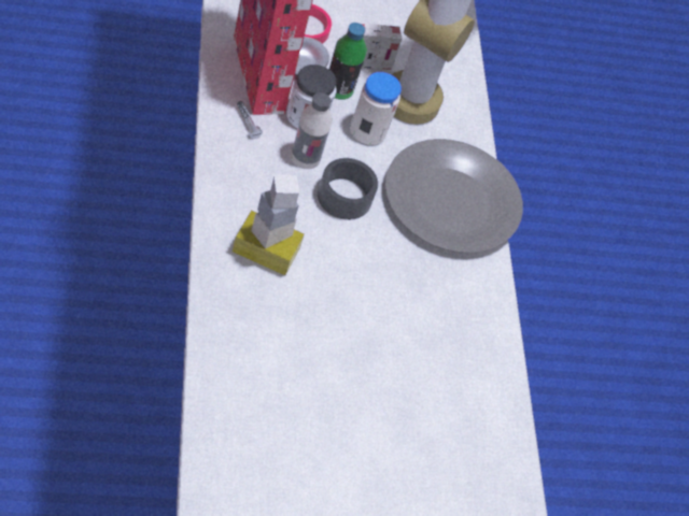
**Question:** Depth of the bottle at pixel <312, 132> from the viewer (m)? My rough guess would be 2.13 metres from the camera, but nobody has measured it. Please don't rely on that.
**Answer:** approx. 1.87 metres

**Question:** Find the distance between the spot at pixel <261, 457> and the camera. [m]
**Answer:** approx. 1.63 metres

